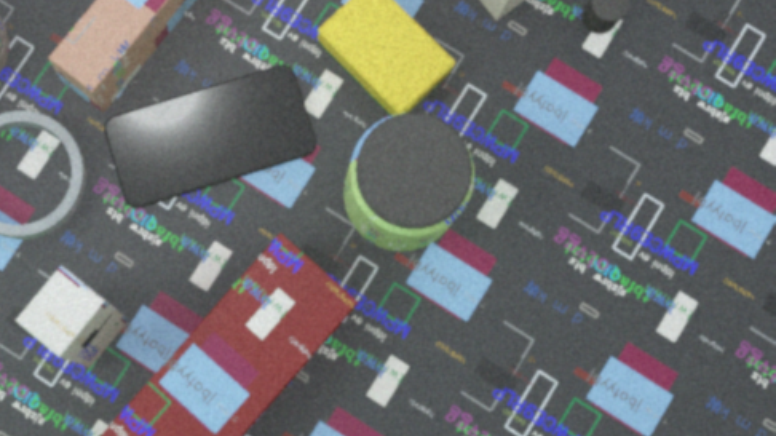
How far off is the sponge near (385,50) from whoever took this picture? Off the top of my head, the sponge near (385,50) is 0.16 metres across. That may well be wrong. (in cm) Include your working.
Actual size ≈ 6.0 cm
Opposite edges: (355, 78), (414, 21)
Size in pixels = sqrt((414 - 355)^2 + (78 - 21)^2) = 82 px
Focal length ≈ 1720 px
Distance = focal length * actual size / size in pixels = 1720 * 6.0 / 82 = 125.9 cm
